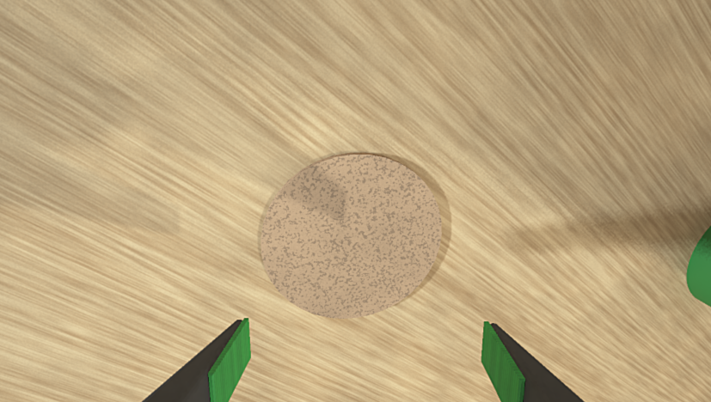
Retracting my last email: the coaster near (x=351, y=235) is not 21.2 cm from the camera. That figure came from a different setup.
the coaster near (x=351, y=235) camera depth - 19.3 cm.
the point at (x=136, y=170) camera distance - 16.5 cm.
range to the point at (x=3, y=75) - 14.3 cm.
